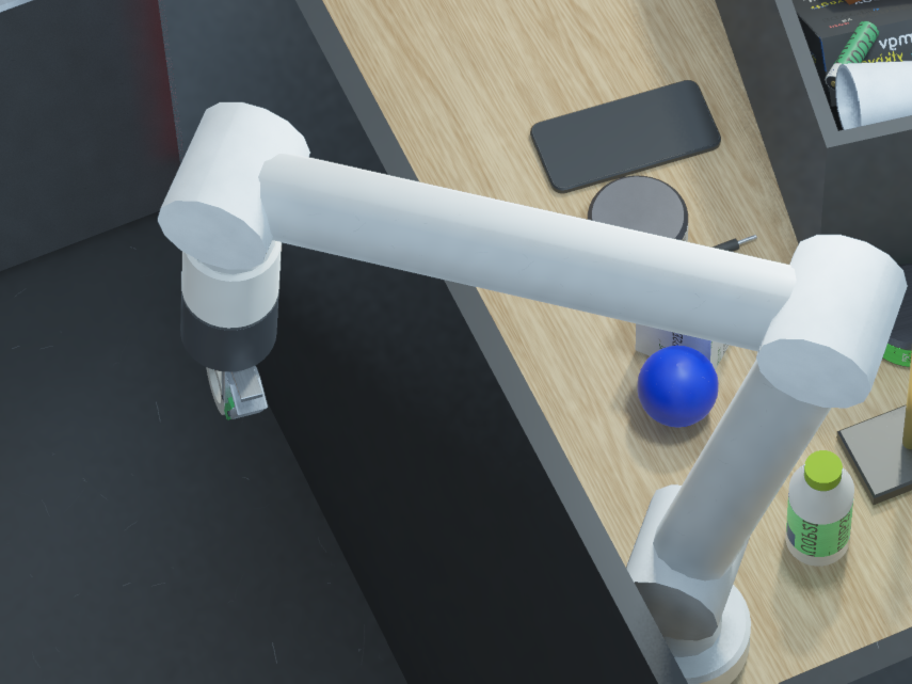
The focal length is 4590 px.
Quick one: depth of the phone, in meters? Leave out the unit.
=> 3.91
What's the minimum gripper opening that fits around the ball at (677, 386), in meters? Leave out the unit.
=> 0.07
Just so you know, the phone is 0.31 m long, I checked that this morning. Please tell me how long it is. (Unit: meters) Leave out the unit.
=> 0.31
